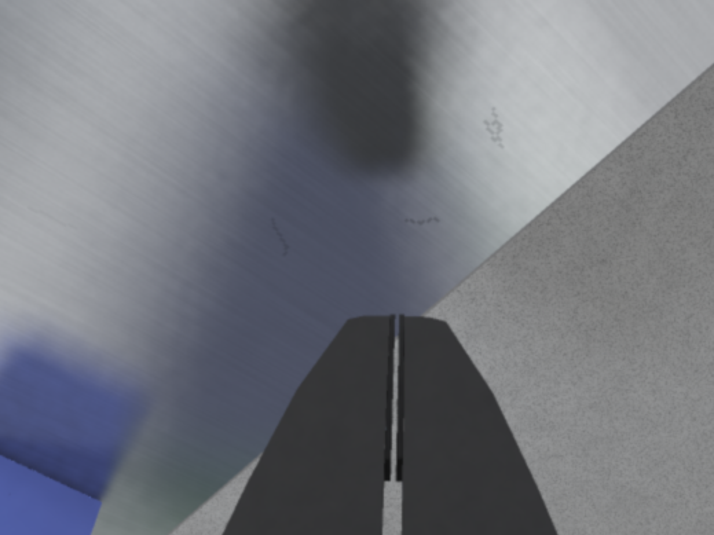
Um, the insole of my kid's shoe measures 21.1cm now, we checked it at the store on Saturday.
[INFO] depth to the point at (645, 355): 114.7cm
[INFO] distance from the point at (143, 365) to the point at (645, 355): 112.7cm
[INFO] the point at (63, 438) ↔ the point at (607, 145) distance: 15cm
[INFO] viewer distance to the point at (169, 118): 13.1cm
